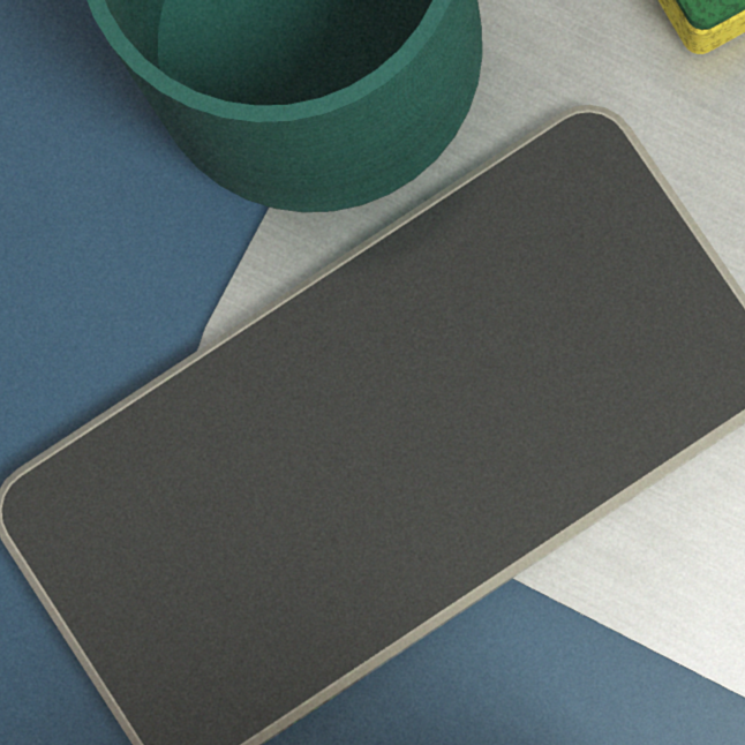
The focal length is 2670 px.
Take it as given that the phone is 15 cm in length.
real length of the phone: 15 cm
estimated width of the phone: 7 cm
